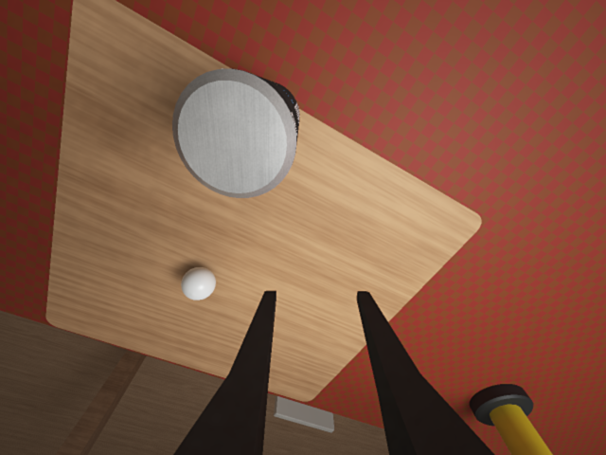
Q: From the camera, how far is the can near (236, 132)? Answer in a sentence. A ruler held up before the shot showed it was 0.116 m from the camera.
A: You said it's 0.116 m.
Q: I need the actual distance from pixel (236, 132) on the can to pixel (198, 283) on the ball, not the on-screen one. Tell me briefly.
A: 0.237 m
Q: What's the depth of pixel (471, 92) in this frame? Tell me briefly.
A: 0.24 m from the camera.
